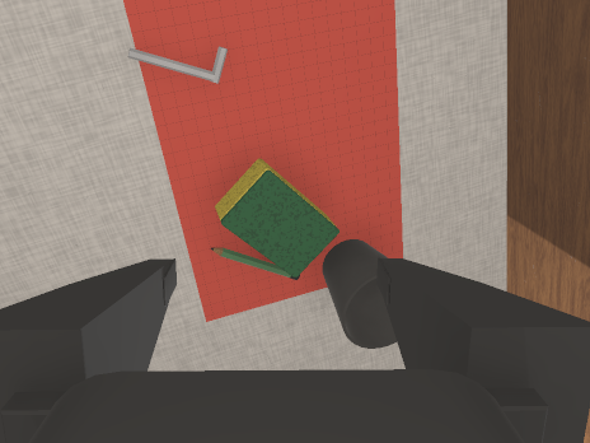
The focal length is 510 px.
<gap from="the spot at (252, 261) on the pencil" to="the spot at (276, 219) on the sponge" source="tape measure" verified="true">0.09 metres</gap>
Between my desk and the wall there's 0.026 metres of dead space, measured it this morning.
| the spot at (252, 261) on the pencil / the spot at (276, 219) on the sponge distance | 0.09 metres |
